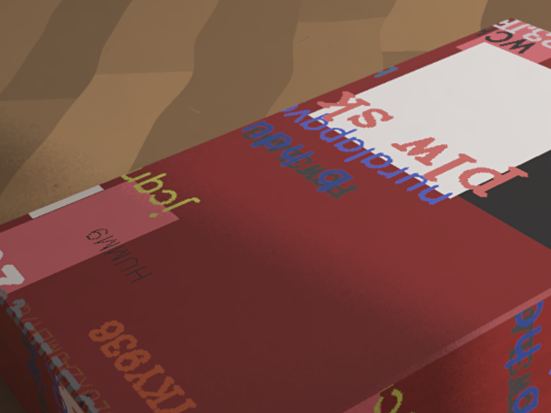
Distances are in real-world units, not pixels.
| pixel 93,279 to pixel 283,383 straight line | 0.05 metres |
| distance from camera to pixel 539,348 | 0.197 metres |
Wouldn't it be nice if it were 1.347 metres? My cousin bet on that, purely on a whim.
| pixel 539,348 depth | 0.197 metres |
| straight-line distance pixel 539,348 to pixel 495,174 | 0.044 metres |
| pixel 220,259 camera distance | 0.209 metres |
